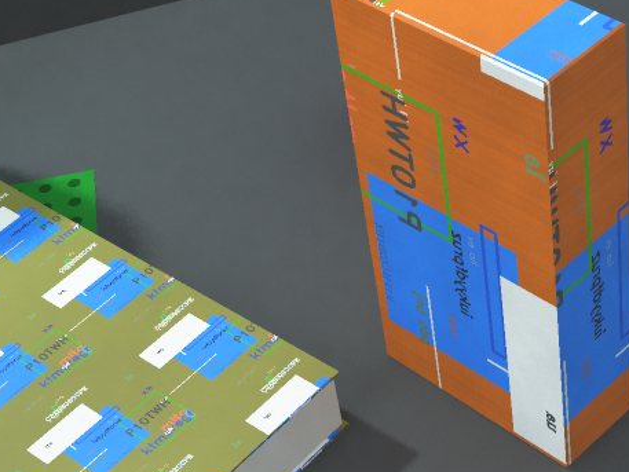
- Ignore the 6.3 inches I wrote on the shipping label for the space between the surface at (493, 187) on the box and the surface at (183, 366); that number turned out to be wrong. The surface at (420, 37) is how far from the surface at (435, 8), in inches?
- About 0.4 inches.
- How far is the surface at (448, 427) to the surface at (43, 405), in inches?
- About 5.7 inches.
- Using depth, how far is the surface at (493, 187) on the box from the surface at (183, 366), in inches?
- About 5.8 inches.
